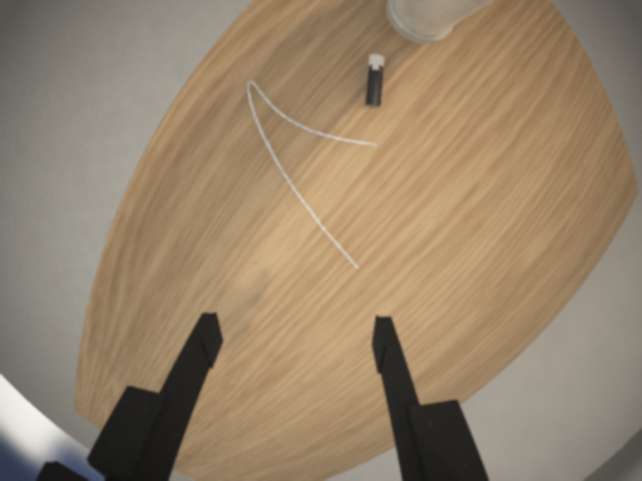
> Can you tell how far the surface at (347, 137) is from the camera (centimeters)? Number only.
32.8
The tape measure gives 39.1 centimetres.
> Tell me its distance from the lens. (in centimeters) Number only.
39.1
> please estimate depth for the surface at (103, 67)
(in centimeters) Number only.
91.4
